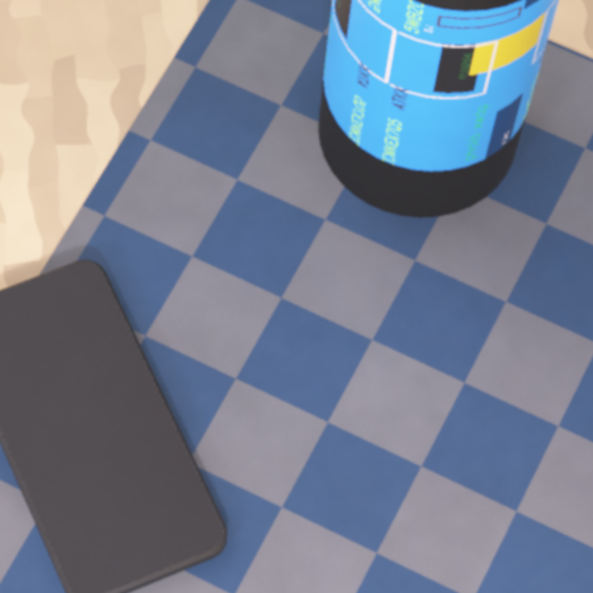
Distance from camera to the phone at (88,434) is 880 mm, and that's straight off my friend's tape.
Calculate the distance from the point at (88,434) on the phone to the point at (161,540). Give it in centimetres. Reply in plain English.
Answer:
The segment joining the point at (88,434) on the phone and the point at (161,540) has a length of 5.5 cm.
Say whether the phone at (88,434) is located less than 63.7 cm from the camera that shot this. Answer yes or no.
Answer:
No.
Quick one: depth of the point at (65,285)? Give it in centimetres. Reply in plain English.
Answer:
The point at (65,285) sits 91 cm from the camera.
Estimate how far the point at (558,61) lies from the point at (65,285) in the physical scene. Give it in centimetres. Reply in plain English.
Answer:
The point at (65,285) and the point at (558,61) are 24.8 cm apart.
